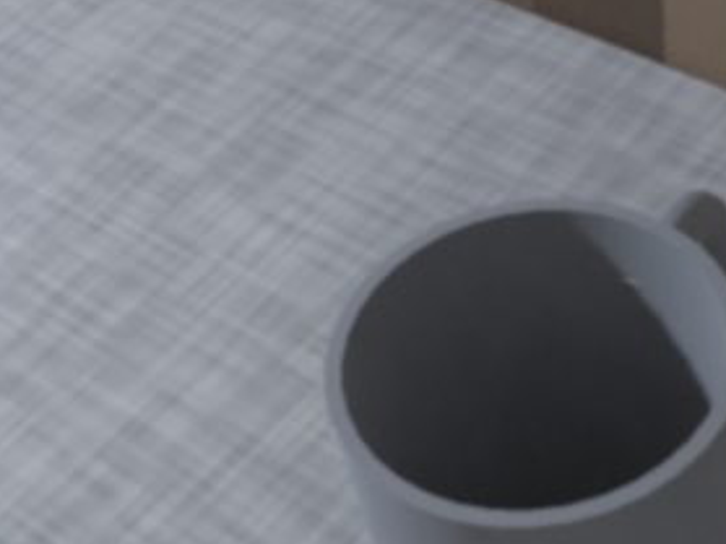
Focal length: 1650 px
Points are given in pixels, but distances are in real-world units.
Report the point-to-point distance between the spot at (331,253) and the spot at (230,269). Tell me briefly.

Roughly 28 mm in a straight line.

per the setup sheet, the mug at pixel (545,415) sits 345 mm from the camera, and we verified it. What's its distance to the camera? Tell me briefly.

345 mm, as you mentioned.

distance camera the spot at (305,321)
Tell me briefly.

435 mm from the camera.

